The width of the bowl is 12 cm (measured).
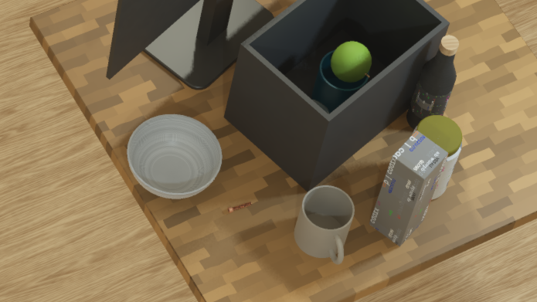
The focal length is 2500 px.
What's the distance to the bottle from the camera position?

325 cm

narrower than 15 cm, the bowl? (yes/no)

yes

